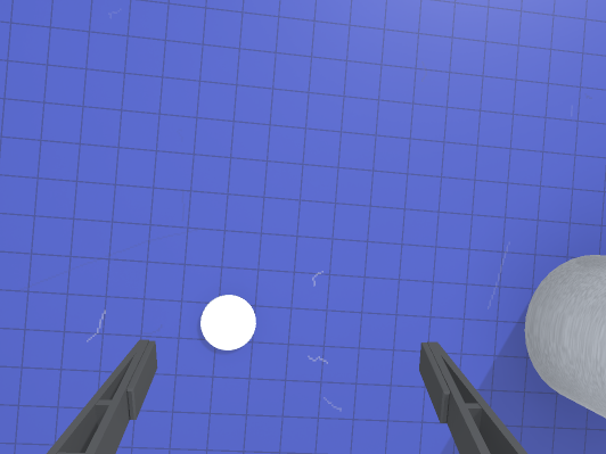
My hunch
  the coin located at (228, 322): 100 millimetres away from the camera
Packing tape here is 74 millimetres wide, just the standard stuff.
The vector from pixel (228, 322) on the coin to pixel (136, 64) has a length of 118 millimetres.
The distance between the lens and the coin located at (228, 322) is 238 millimetres.
